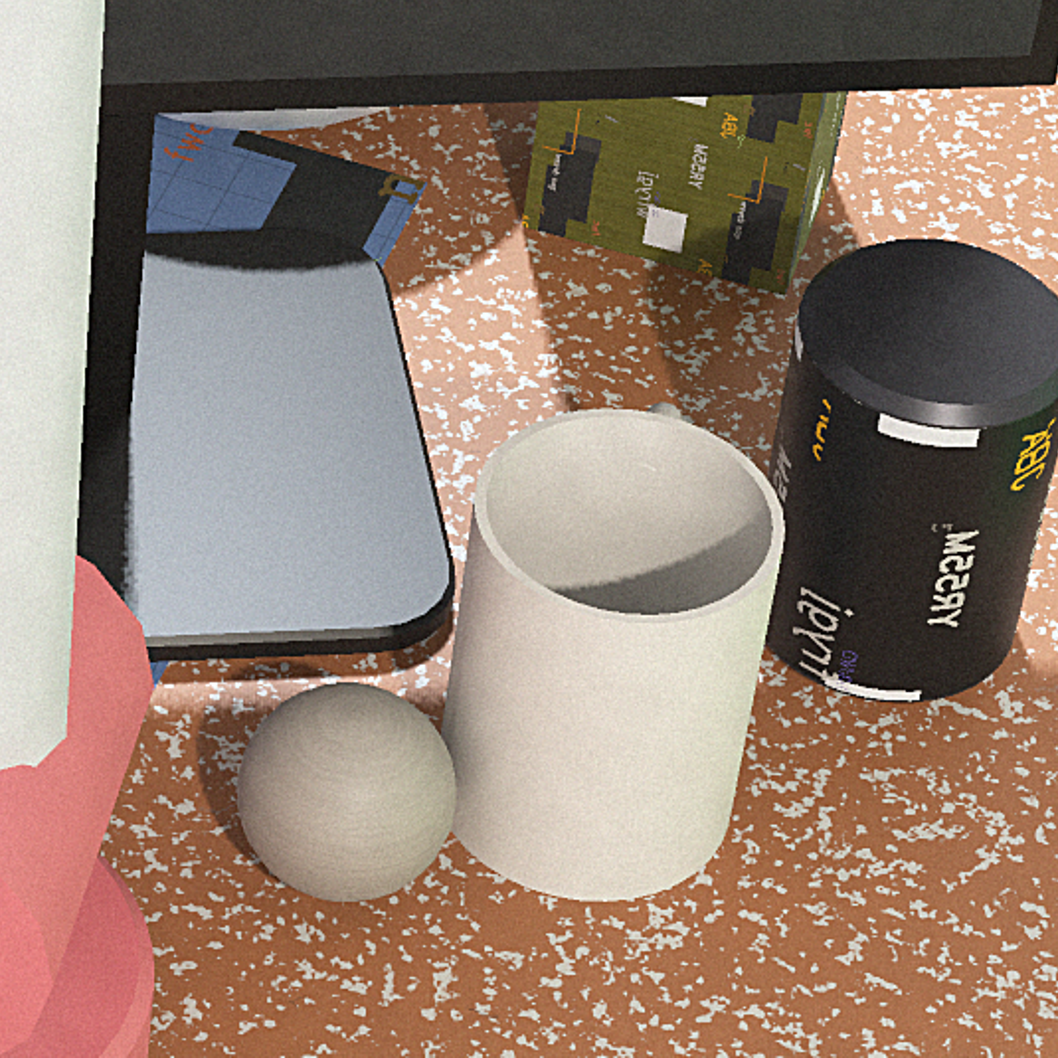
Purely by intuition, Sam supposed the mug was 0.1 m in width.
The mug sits 1.37 m from the camera.
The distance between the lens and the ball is 1.38 m.
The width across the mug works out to 0.08 m.
